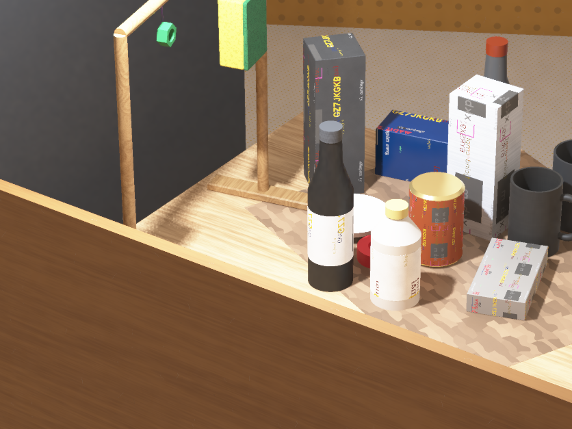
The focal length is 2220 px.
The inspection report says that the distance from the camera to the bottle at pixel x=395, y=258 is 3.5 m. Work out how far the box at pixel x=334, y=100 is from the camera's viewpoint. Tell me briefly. 3.77 m.
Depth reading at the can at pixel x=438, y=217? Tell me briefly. 3.61 m from the camera.
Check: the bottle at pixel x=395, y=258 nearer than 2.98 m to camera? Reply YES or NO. NO.
